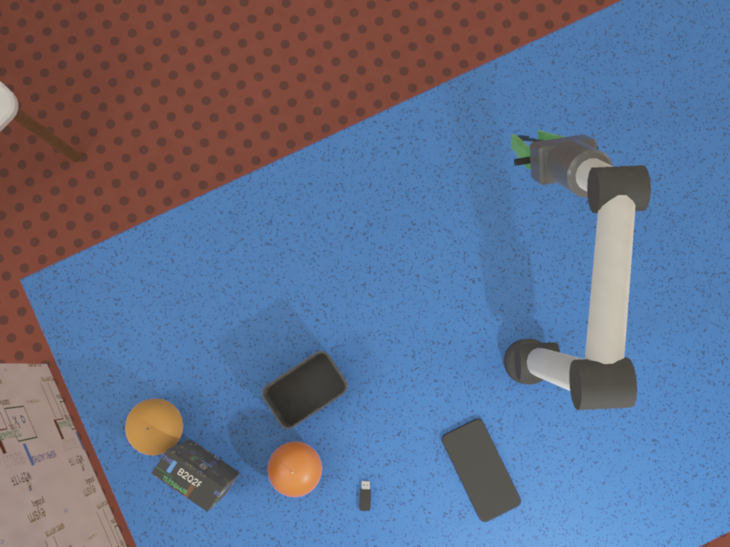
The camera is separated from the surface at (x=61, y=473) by 2.018 m.
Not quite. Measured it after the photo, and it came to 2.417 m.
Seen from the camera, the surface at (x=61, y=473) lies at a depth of 2.417 m.
